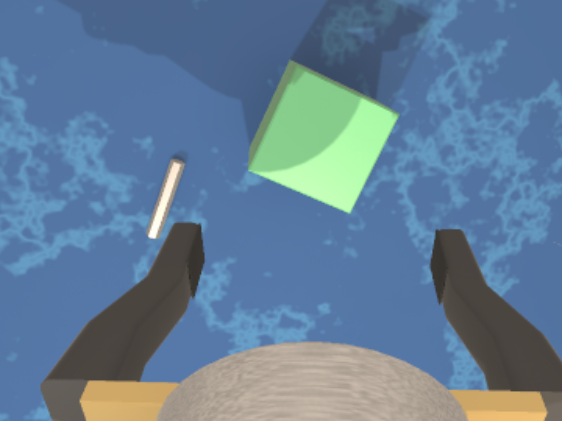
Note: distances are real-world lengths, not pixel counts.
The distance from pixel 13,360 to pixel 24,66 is 17 cm.
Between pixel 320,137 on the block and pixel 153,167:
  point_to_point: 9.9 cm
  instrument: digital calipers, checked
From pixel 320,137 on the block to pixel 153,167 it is 9.9 cm.
